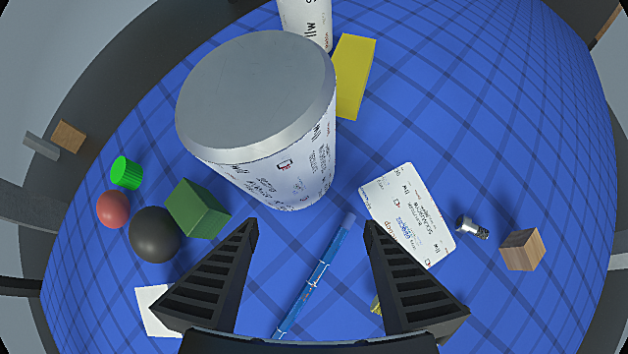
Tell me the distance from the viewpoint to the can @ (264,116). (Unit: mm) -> Around 73mm.
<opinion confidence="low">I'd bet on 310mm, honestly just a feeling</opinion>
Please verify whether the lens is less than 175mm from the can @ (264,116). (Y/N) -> Y.
